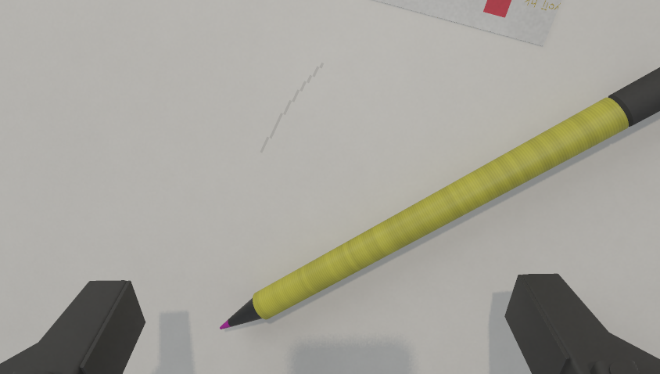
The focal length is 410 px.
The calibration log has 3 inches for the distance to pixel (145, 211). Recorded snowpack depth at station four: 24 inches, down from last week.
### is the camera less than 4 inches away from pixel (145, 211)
yes

